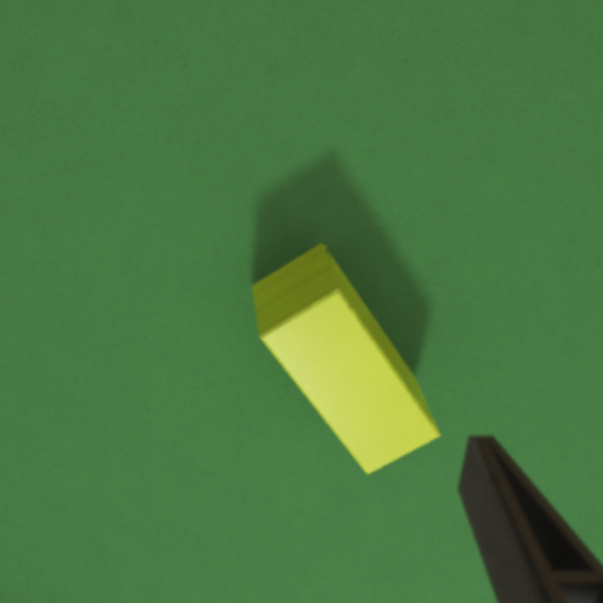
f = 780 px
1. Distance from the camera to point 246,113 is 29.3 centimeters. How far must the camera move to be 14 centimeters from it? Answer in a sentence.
It works out to 15.3 centimeters.
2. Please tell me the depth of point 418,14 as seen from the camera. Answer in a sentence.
The depth at point 418,14 is 28.4 centimeters.
